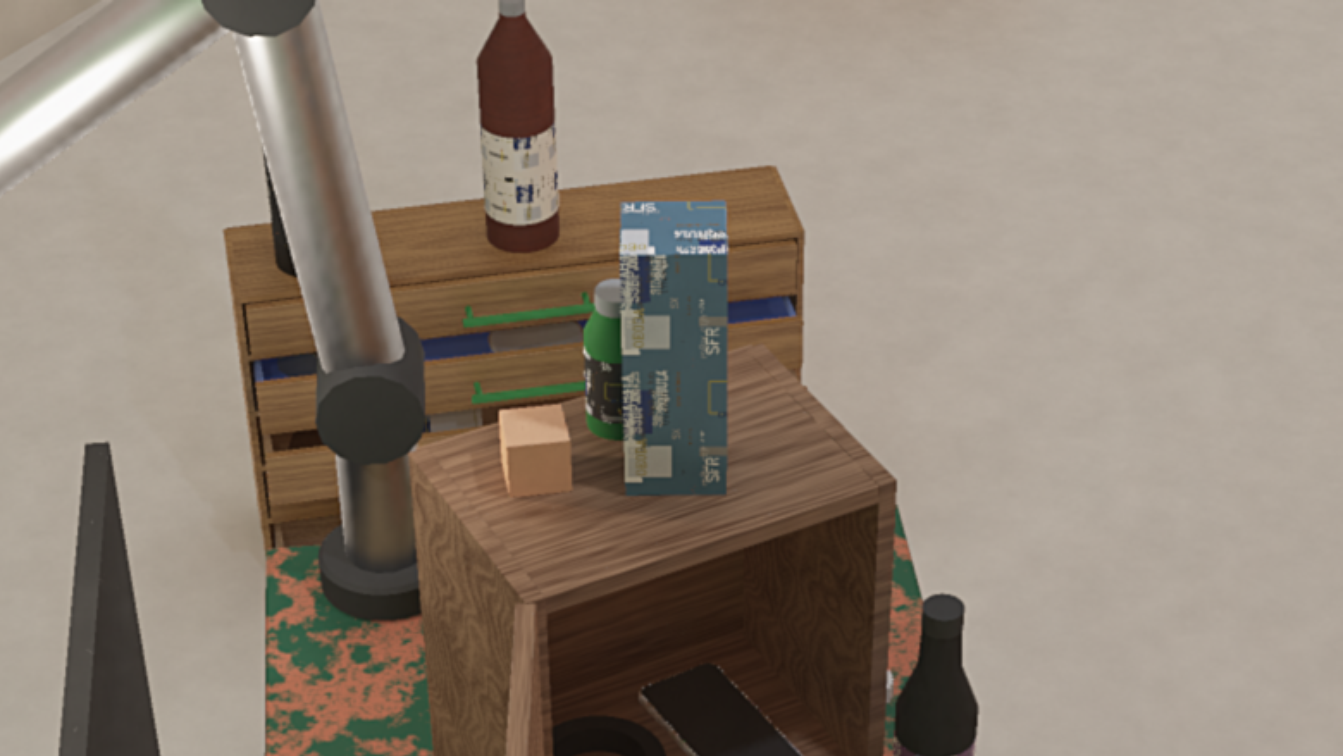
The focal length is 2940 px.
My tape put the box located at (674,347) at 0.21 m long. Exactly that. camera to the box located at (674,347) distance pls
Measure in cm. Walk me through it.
Real span ≈ 21.0 cm (given)
Edges: (674, 202), (674, 495)
Span in the image = 495 - 202 = 293 px
Distance = focal length · real span / span in the image = 2940 · 21.0 / 293 = 210.7 cm
